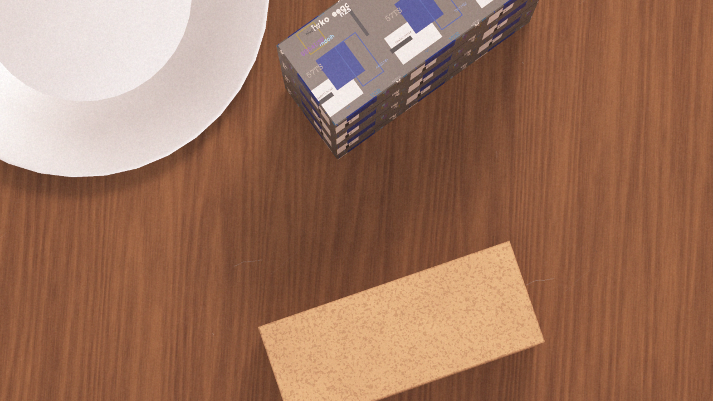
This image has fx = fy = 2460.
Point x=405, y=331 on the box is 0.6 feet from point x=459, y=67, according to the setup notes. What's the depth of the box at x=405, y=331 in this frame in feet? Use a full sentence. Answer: Measured from the camera, the box at x=405, y=331 is 4.8 feet away.
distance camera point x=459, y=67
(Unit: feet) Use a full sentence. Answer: The camera sees point x=459, y=67 at a depth of 5.1 feet.
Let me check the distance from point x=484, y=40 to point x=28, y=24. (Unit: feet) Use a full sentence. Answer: Measured point to point, point x=484, y=40 and point x=28, y=24 are 1 foot apart.
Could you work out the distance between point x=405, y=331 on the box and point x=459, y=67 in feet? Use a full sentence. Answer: From point x=405, y=331 on the box to point x=459, y=67 it is 0.6 feet.
